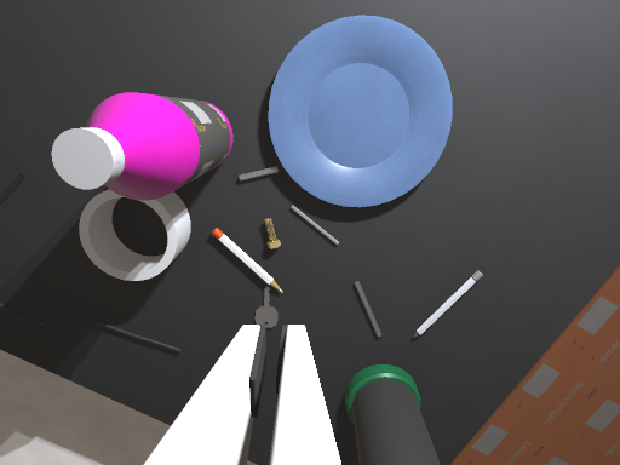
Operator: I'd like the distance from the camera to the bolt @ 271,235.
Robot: Approximately 42.8 cm.
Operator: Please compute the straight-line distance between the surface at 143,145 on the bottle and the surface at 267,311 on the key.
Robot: Approximately 27.6 cm.
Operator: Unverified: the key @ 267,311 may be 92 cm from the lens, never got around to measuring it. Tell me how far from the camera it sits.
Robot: Approximately 46.1 cm.
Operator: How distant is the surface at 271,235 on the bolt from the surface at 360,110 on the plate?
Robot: Approximately 15.7 cm.
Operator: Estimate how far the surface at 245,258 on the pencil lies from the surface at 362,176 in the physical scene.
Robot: Approximately 15.4 cm.
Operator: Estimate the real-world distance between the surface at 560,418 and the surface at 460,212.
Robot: Approximately 160.5 cm.
